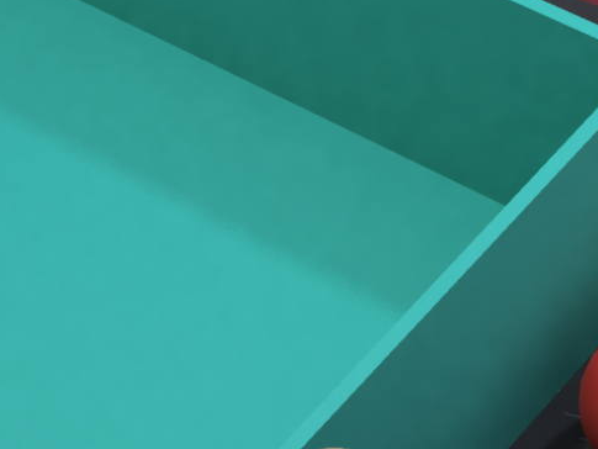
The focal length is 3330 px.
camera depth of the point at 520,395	1.26 metres
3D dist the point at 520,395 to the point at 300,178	0.16 metres
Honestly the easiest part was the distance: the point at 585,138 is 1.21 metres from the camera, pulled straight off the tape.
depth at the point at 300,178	1.37 metres
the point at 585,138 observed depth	1.21 metres
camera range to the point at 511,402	1.25 metres
